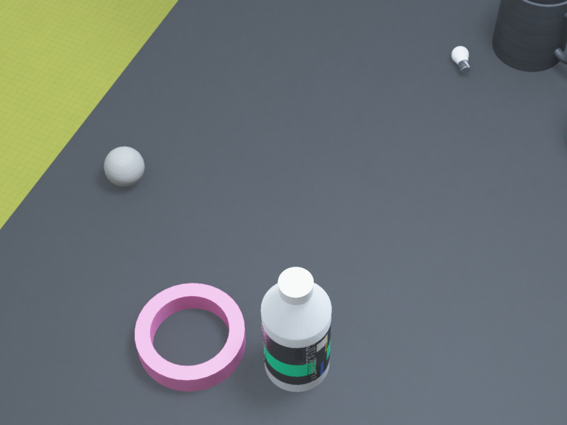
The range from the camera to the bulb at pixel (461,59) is 1231 mm.
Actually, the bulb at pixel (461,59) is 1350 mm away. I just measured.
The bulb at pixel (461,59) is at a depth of 1350 mm.
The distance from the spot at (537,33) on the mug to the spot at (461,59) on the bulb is 99 mm.
